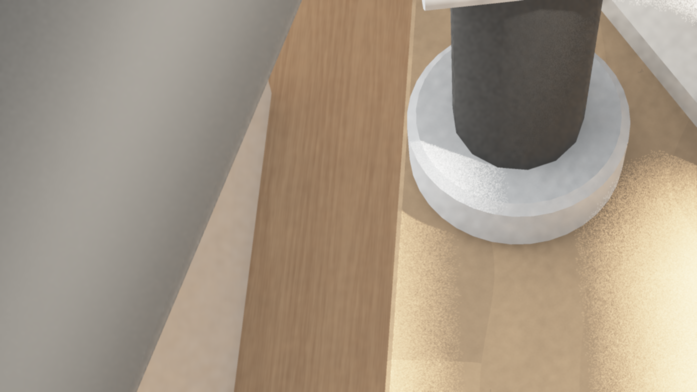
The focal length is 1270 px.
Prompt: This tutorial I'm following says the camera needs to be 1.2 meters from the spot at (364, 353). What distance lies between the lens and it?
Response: 1.513 meters

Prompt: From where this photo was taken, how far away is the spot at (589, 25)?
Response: 0.458 meters

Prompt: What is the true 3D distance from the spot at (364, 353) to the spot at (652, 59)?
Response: 0.971 meters

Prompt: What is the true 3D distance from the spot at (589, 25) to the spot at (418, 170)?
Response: 0.119 meters

